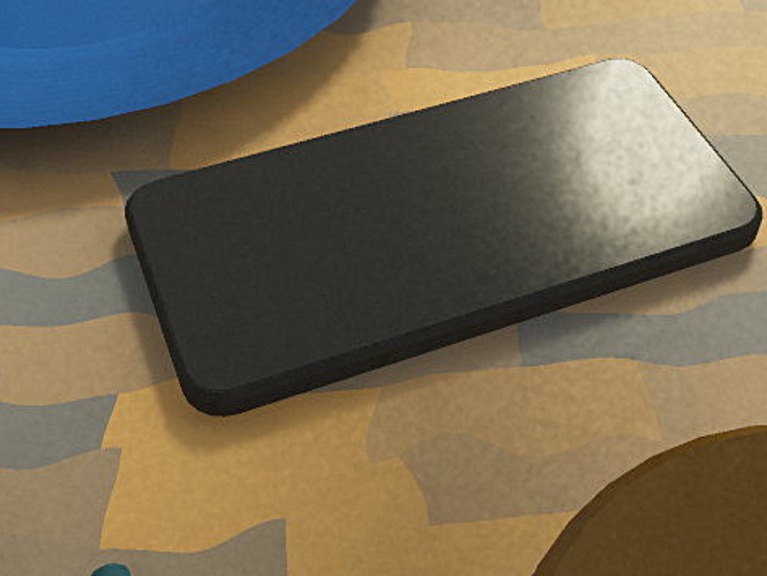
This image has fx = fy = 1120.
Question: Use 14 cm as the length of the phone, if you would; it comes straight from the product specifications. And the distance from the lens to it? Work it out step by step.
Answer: Physical span ≈ 14.0 cm, as given
Edge pixels: (156, 310), (700, 133)
Span in pixels = √((700 - 156)² + (310 - 133)²) = 572 px
Depth = focal length · physical span / span in pixels = 1120 · 14.0 / 572 = 27.4 cm
